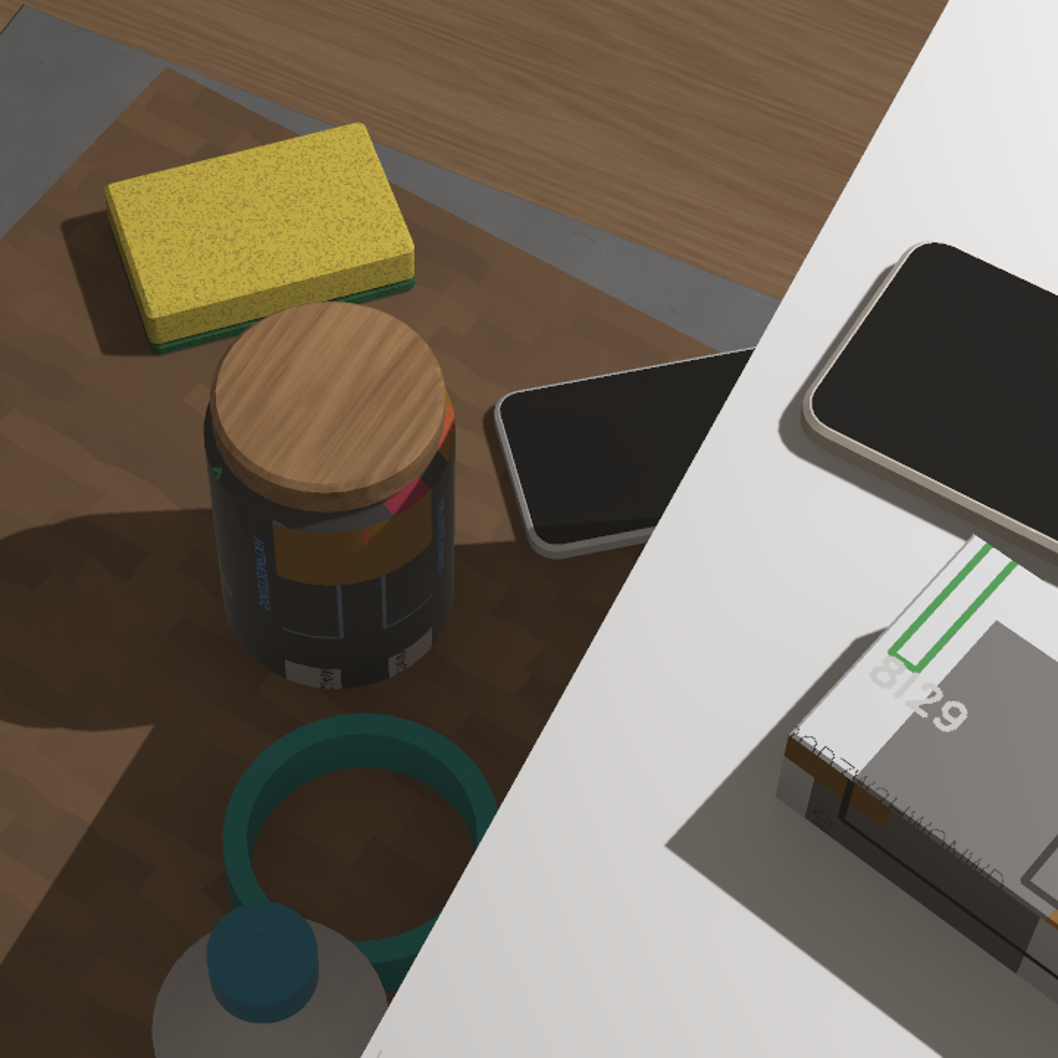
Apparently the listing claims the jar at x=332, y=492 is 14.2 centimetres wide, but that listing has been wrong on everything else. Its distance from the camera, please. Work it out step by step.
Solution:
Real span ~ 7.9 cm
Edge pixels: (210, 495), (454, 495)
Apparent span = 454 - 210 = 244 px
Focal length ~ 2780 px
Distance = focal length * real span / apparent span = 2780 * 7.9 / 244 = 90.0 cm
